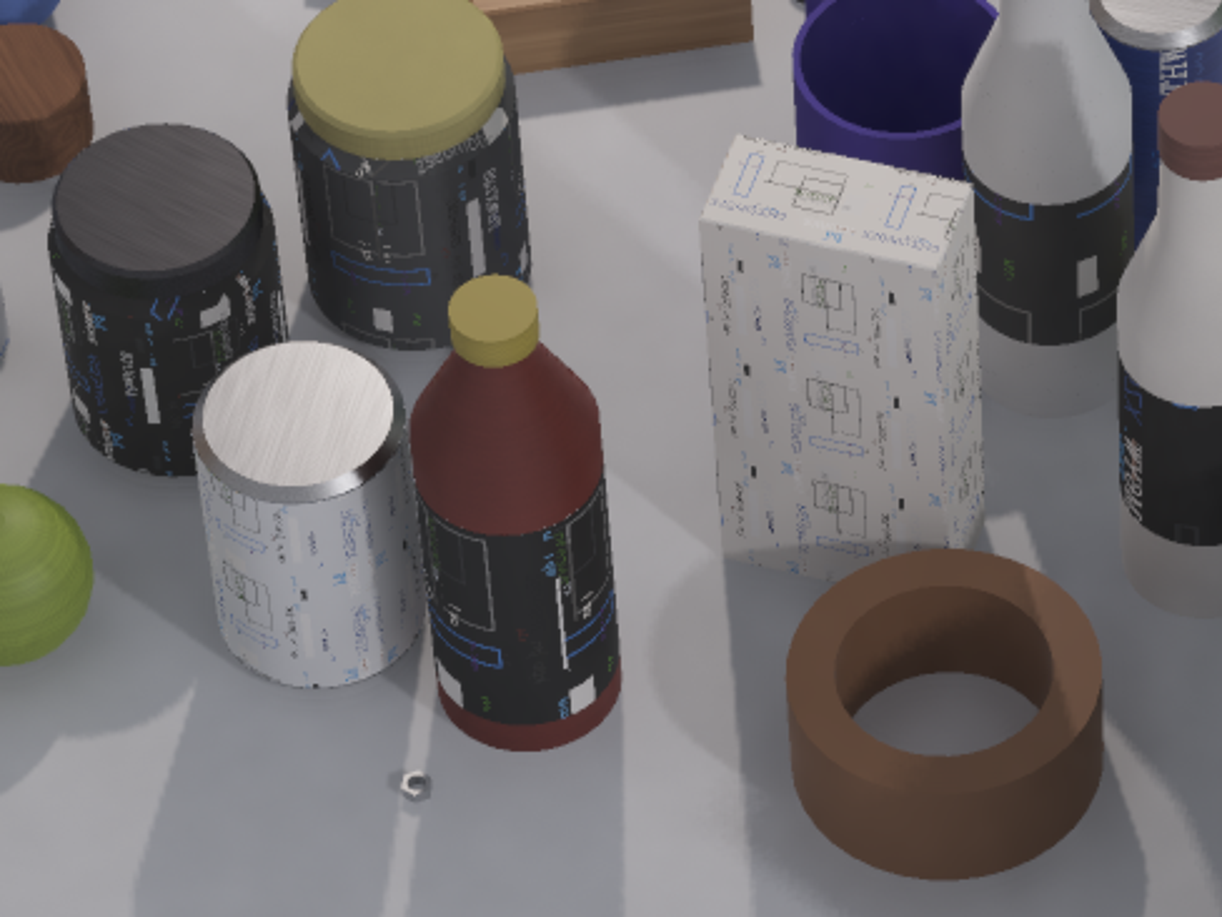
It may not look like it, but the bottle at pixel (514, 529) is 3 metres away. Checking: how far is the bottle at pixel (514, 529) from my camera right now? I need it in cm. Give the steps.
Distance ≈ 300.0 cm, as given
There's nothing to calculate: the depth is 300.0 cm.
